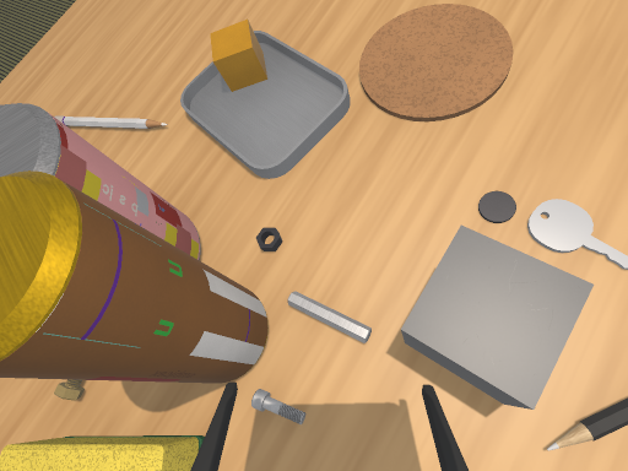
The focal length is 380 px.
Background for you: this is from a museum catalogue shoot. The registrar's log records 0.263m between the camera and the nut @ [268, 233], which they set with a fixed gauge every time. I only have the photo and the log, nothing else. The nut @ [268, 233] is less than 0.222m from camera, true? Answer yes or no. No
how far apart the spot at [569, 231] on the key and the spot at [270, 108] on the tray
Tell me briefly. I get 0.227m.
